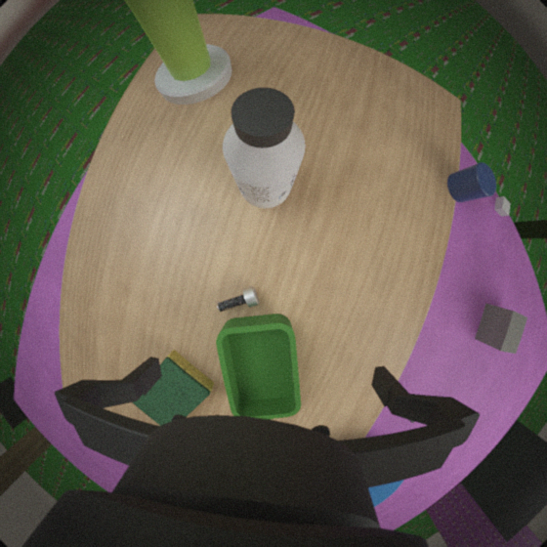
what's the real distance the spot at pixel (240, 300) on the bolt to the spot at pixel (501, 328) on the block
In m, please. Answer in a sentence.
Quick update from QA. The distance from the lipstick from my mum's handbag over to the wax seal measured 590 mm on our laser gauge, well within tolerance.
In the real scene, the spot at pixel (240, 300) on the bolt and the spot at pixel (501, 328) on the block are separated by 0.328 m, point to point.
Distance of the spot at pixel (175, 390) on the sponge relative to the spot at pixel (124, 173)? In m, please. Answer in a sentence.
As the crow flies, the spot at pixel (175, 390) on the sponge to the spot at pixel (124, 173) is 0.241 m.
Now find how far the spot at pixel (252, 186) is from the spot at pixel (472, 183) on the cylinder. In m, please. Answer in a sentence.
The straight-line distance between the spot at pixel (472, 183) on the cylinder and the spot at pixel (252, 186) is 0.232 m.
